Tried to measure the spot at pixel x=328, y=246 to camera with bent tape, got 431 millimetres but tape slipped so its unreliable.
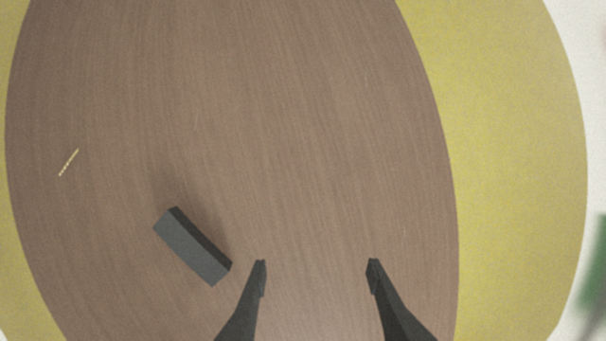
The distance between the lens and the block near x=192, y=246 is 185 millimetres.
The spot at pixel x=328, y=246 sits 226 millimetres from the camera.
